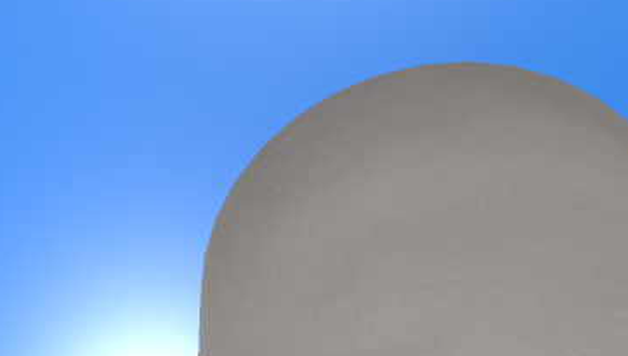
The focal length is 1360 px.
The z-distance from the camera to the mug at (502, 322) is 128 mm.
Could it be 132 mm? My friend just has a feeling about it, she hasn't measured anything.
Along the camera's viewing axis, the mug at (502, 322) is 128 mm out.
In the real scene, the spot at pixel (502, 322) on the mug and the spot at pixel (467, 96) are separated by 60 mm, point to point.
